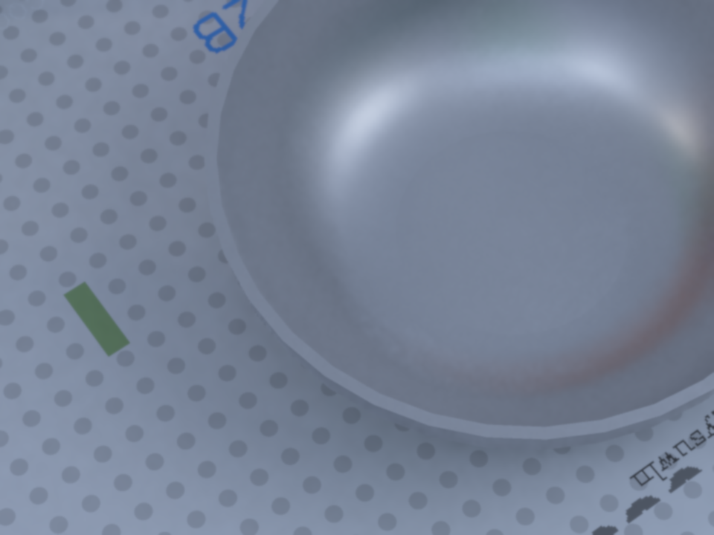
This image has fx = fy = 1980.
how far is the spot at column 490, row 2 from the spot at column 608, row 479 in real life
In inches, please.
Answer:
5.1in
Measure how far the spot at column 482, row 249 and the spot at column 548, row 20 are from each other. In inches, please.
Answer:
2.6in
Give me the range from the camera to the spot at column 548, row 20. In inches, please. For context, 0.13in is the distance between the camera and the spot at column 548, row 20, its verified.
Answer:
It looks closer to 20.5in, so I'd double-check that 0.13in.
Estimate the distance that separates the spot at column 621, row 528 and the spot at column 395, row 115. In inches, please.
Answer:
4.9in
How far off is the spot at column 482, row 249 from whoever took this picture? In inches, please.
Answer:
19.8in
